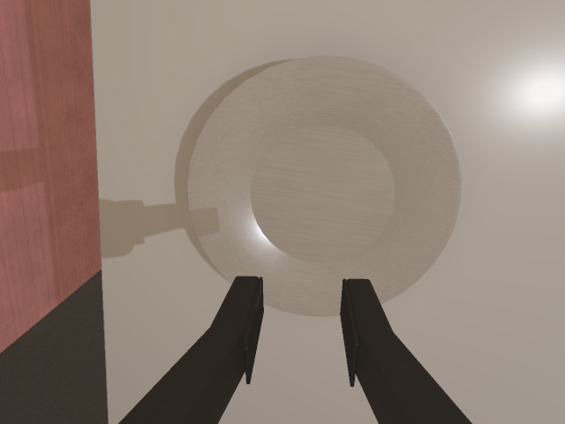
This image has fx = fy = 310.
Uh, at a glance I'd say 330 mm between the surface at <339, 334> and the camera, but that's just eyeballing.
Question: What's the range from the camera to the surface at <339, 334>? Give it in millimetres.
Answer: 253 mm

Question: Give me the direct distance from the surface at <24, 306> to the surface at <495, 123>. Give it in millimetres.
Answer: 848 mm

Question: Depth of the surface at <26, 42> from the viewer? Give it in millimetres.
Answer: 556 mm

